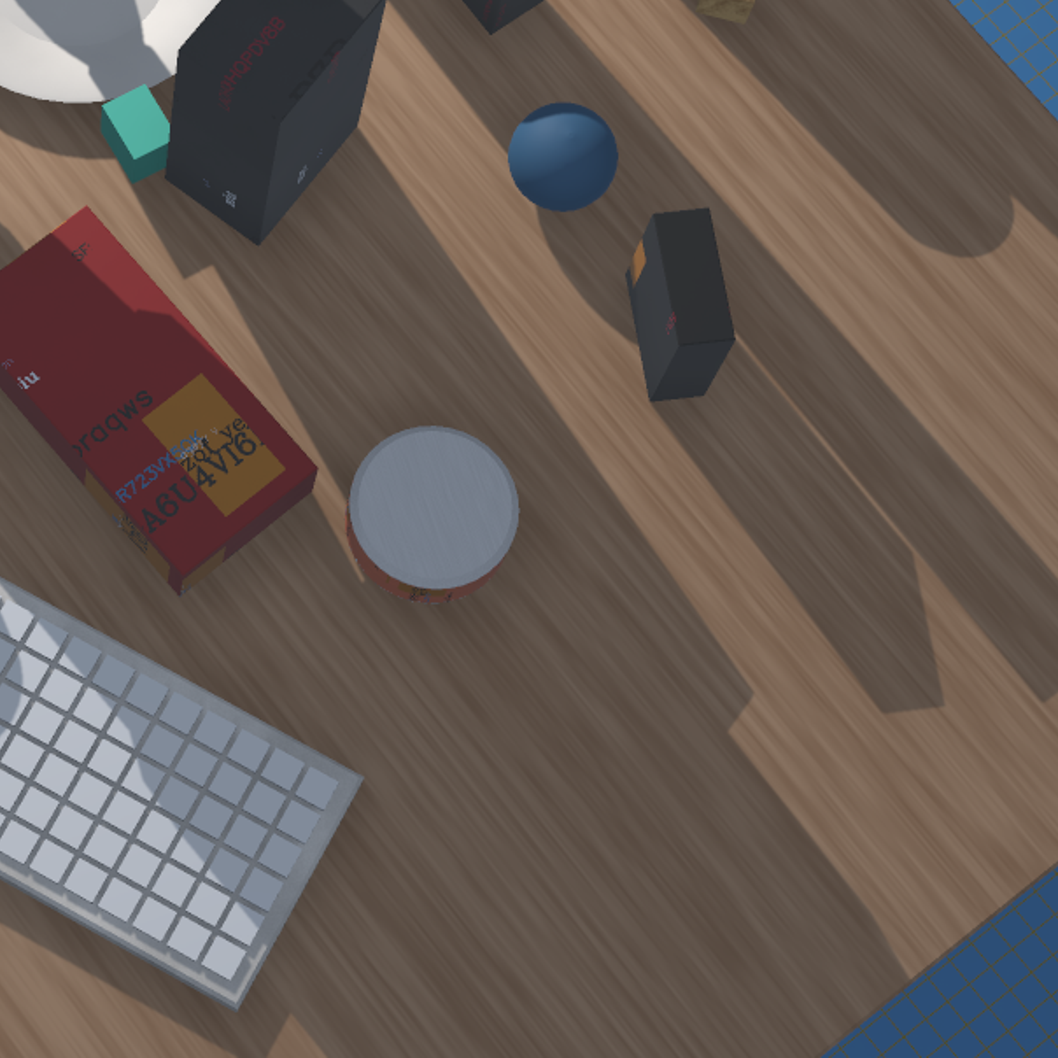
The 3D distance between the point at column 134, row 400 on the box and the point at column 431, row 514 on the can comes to 0.16 m.
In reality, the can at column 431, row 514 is 0.09 m wide.
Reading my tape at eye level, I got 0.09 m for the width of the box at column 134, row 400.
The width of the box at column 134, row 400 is 0.09 m.
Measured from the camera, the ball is 1.73 m away.
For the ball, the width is 0.05 m.
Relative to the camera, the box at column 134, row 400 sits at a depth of 1.69 m.
